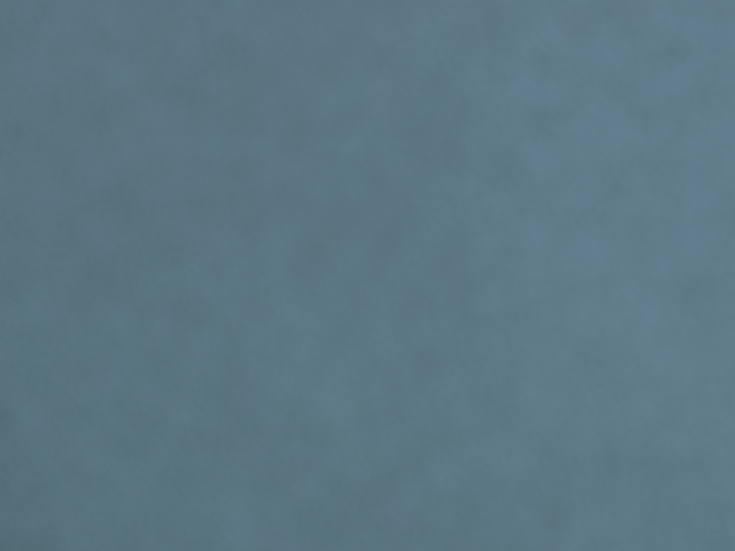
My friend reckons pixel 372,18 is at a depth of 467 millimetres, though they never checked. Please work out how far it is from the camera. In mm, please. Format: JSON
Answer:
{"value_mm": 358}
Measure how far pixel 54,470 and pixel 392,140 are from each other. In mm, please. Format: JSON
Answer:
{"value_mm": 77}
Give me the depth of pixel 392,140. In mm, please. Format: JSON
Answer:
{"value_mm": 364}
